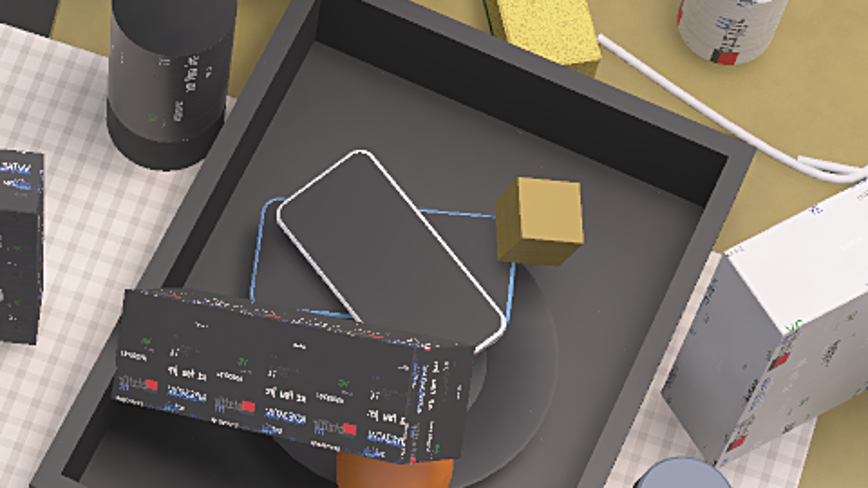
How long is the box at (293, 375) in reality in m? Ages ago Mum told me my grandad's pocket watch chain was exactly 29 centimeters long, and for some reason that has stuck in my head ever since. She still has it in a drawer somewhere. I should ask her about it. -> 0.21
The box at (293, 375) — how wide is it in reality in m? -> 0.07
